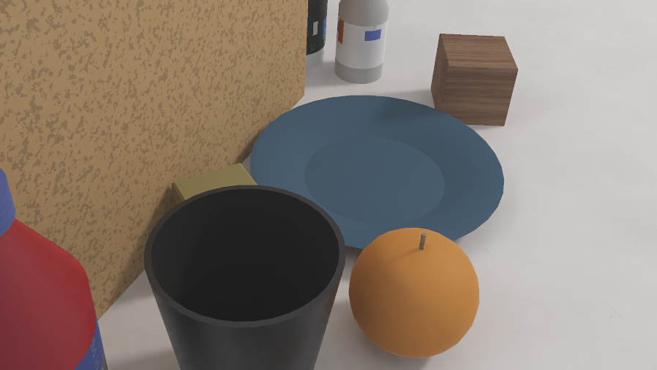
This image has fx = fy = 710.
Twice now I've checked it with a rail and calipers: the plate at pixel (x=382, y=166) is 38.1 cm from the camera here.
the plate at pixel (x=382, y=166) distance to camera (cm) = 38.1
